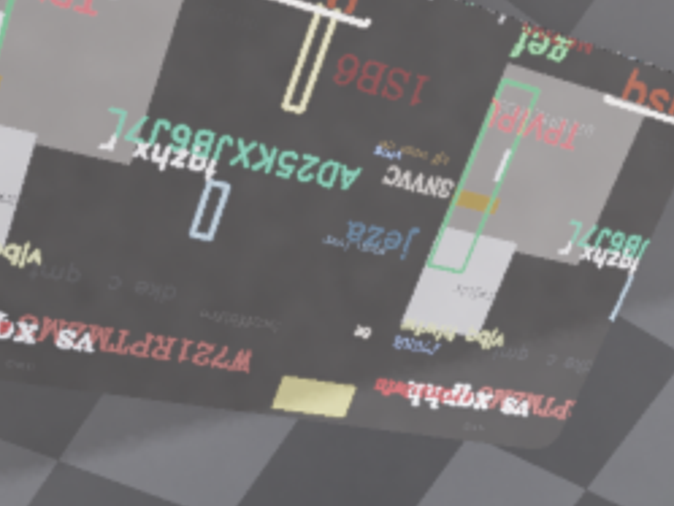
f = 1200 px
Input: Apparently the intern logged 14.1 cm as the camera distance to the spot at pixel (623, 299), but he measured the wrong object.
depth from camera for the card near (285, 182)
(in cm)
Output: 13.3 cm
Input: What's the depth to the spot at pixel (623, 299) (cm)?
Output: 15.9 cm
